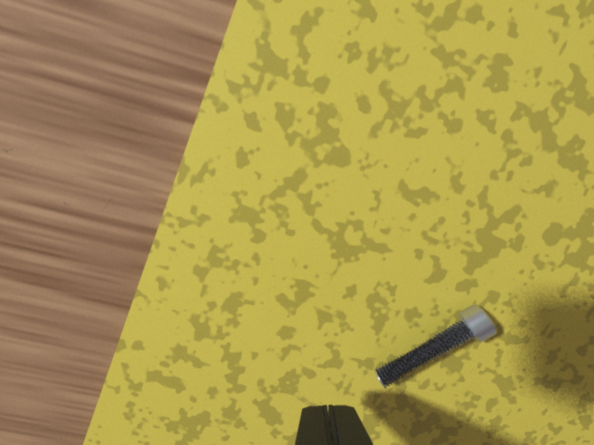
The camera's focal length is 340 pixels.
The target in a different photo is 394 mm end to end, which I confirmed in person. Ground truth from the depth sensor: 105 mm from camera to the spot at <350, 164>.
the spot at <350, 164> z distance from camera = 105 mm
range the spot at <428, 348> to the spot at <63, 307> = 124 mm
